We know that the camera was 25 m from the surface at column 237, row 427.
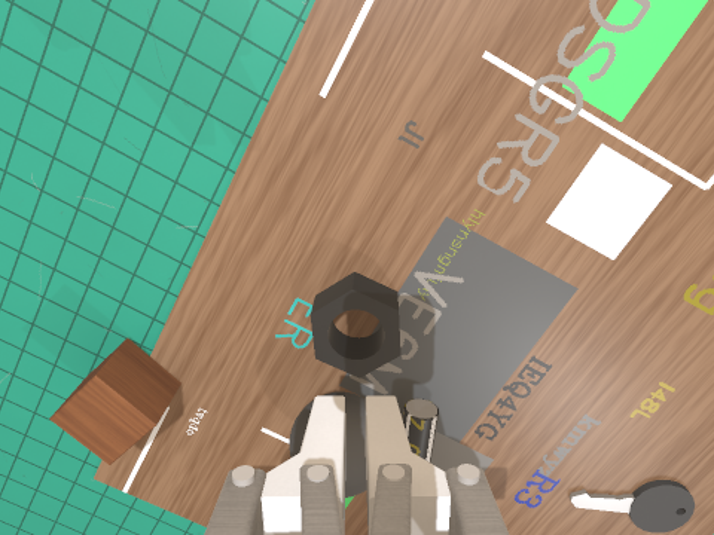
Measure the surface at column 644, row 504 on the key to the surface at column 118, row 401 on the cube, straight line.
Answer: 22.4 centimetres.
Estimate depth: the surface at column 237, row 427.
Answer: That 25 m doesn't fit this picture. I'd estimate 24.6 centimetres.
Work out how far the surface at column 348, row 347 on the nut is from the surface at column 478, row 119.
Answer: 9.6 centimetres.
